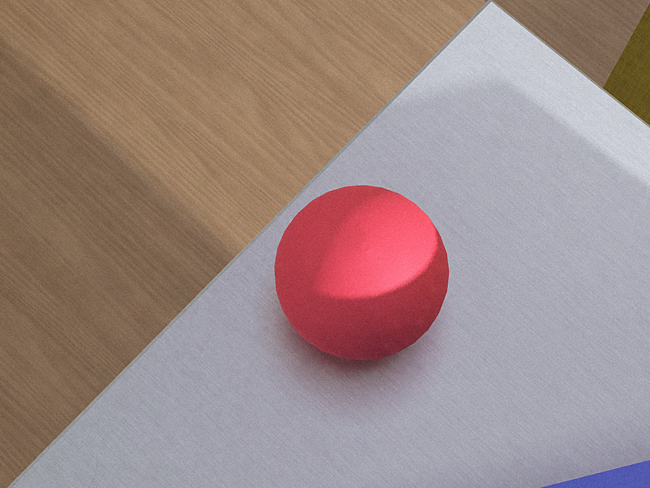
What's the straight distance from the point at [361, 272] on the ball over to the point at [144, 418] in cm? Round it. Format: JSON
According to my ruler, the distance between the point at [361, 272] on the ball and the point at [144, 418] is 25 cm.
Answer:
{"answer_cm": 25}
